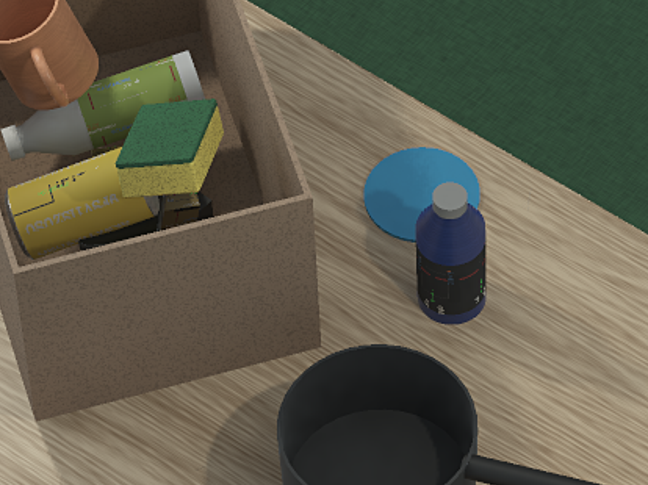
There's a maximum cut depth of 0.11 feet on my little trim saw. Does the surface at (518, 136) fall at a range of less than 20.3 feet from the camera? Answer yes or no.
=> yes
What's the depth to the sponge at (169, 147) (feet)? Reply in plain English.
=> About 13 feet.
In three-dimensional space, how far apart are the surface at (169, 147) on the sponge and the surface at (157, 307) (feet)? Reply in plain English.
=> Around 0.5 feet, point to point.
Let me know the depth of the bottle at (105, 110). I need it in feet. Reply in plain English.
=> The camera is 13.6 feet from the bottle at (105, 110).
